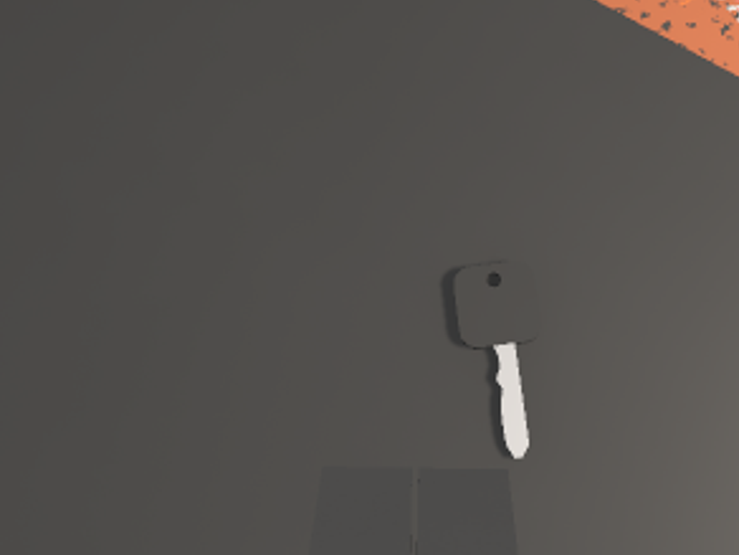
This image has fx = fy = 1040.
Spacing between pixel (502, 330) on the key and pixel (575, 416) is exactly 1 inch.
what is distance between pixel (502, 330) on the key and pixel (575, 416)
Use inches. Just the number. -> 1
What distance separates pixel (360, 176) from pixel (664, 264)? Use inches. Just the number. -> 3
